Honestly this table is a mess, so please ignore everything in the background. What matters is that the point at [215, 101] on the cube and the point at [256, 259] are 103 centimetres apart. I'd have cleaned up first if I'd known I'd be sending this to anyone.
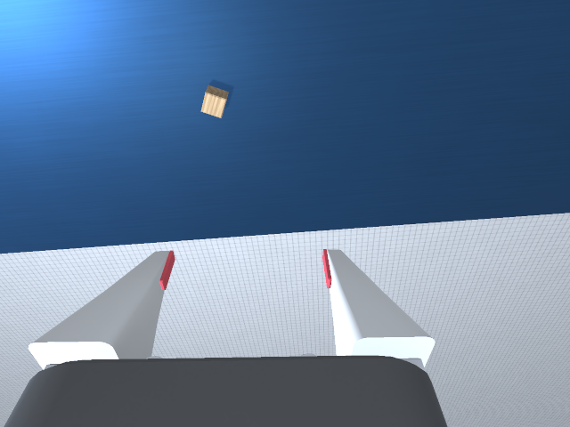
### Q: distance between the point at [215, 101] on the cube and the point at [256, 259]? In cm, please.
103 cm

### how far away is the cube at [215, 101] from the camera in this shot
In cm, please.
about 27.3 cm

